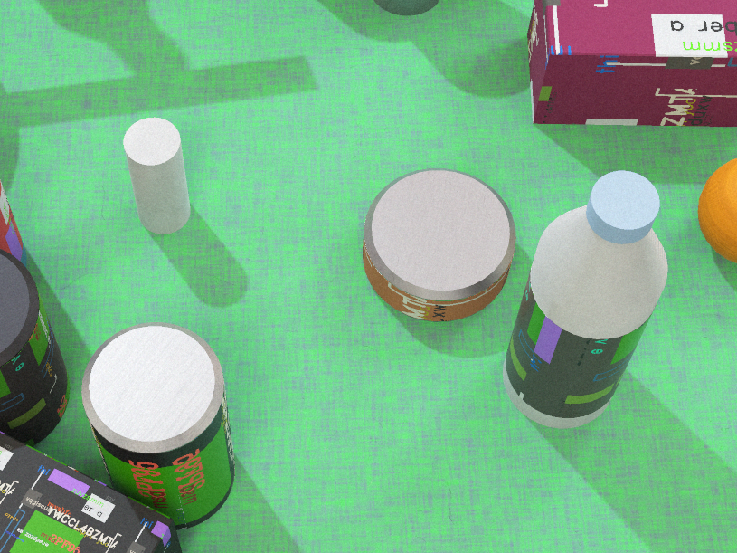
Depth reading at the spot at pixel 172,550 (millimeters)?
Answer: 712 mm
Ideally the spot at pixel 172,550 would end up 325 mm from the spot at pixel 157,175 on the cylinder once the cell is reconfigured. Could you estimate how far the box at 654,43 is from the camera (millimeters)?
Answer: 828 mm
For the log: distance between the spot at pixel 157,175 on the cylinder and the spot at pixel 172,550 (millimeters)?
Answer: 204 mm
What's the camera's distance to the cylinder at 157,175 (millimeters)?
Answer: 784 mm
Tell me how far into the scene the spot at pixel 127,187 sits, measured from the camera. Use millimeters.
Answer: 855 mm
